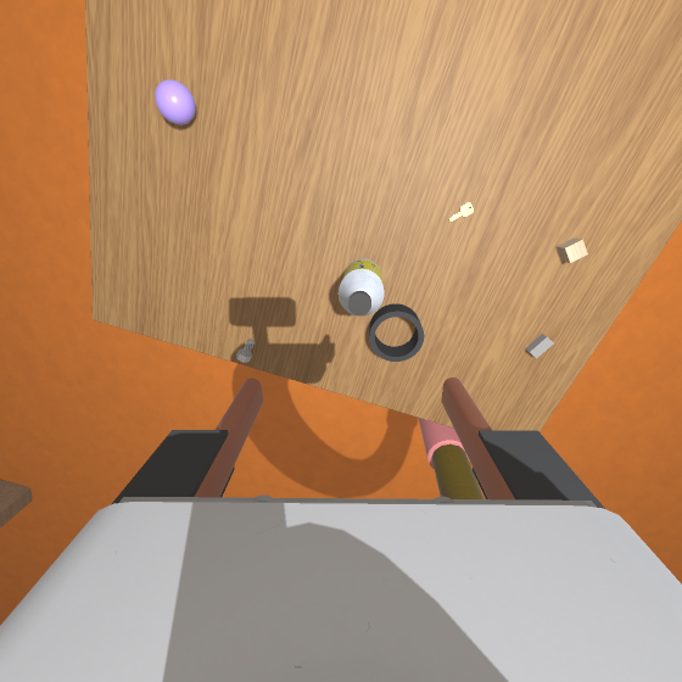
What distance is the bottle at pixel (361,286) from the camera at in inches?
16.8 inches or so.

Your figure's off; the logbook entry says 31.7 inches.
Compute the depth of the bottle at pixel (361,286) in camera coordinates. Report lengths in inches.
31.7 inches, as you mentioned.

